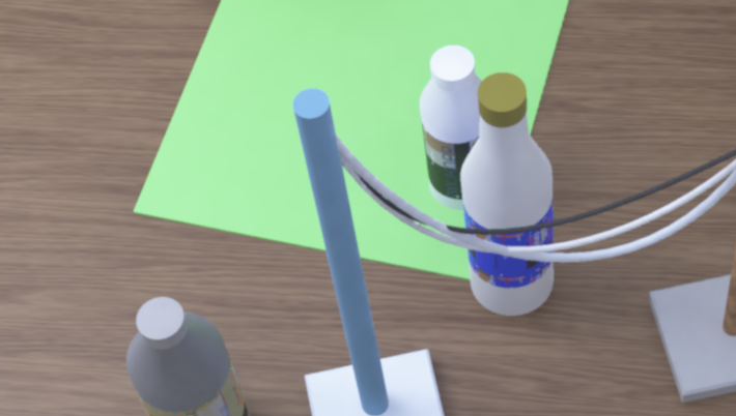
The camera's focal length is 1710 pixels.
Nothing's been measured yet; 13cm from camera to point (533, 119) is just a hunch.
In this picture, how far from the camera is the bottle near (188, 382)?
approx. 108.2cm

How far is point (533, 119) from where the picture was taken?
approx. 131.4cm

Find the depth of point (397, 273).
approx. 125.5cm

